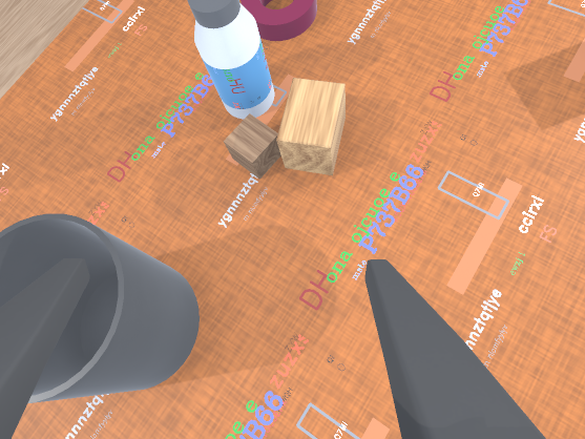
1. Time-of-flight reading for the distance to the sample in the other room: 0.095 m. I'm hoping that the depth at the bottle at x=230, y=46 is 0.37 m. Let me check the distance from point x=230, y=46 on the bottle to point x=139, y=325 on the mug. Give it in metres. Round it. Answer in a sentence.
Taking depth into account, point x=230, y=46 on the bottle and point x=139, y=325 on the mug are 0.18 m apart.
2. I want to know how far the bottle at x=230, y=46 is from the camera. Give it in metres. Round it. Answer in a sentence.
The distance between the lens and the bottle at x=230, y=46 is 0.28 m.
